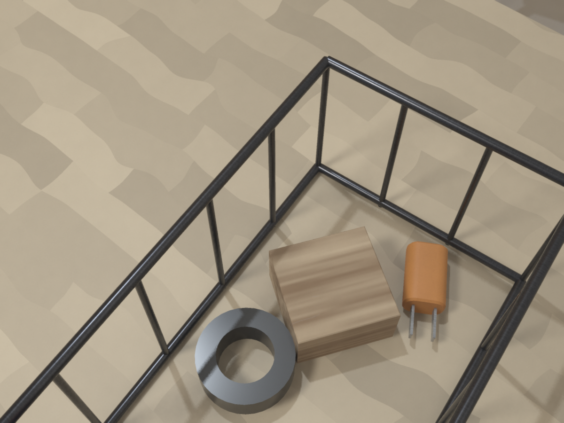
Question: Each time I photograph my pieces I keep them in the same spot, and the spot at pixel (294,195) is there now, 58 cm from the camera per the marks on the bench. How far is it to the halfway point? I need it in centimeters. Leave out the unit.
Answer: 29

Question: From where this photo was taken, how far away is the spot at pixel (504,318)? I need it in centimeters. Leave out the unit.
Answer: 46

